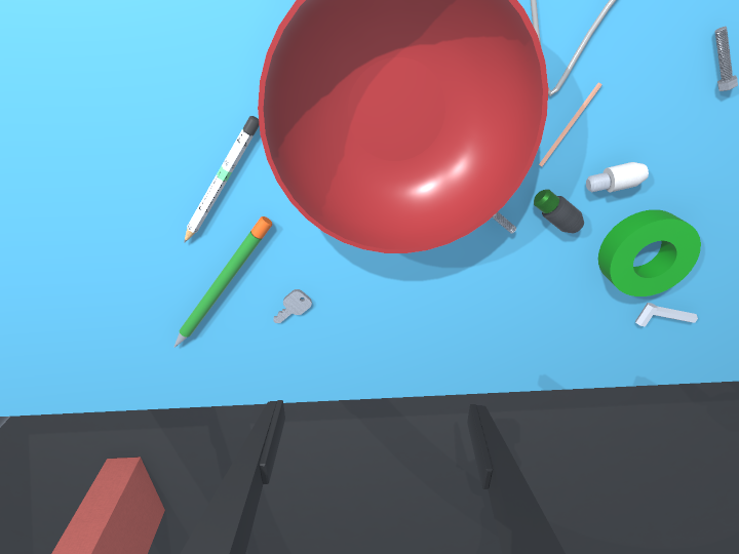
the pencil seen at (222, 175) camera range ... 29.5cm
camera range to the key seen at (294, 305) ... 35.4cm
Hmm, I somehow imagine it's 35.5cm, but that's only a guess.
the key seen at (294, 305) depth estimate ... 35.4cm
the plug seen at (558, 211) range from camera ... 30.3cm
